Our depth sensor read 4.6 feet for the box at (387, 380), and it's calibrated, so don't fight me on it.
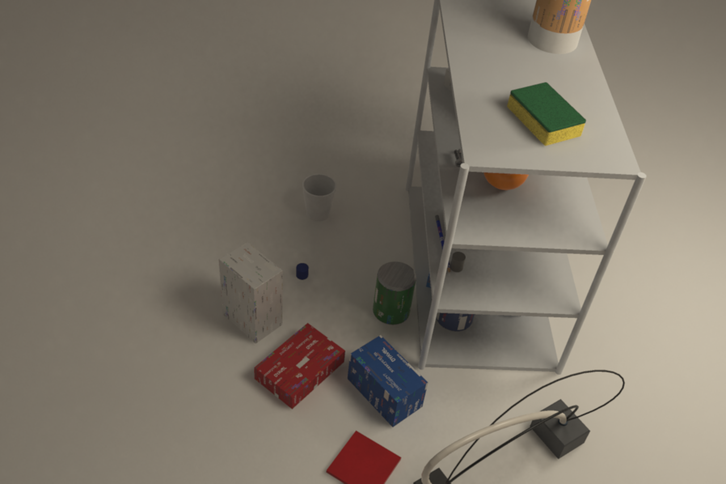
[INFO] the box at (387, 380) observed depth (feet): 4.6
